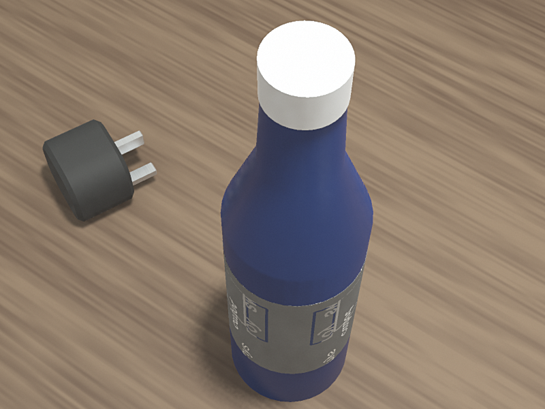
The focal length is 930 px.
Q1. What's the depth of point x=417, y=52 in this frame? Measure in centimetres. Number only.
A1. 58.5

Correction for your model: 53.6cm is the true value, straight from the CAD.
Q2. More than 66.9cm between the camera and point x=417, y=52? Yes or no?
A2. no

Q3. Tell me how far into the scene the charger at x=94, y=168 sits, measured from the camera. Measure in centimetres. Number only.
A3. 45

